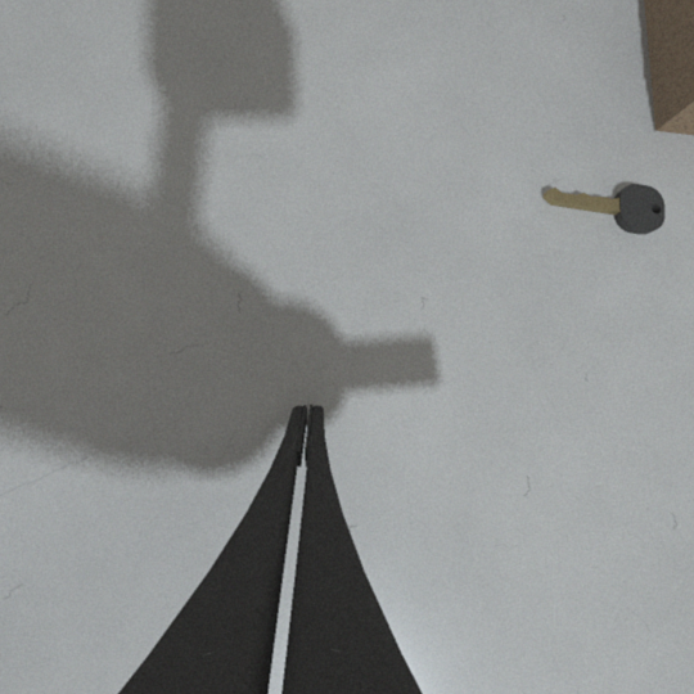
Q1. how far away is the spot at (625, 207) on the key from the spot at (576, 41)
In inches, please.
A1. Measured point to point, the spot at (625, 207) on the key and the spot at (576, 41) are 2.9in apart.

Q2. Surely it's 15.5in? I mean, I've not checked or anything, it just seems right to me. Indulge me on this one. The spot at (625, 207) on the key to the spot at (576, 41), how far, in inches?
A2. A string stretched from the spot at (625, 207) on the key to the spot at (576, 41) would measure 2.9in.

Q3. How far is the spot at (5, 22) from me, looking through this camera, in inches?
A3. The distance from the camera to the spot at (5, 22) is 5.6in.

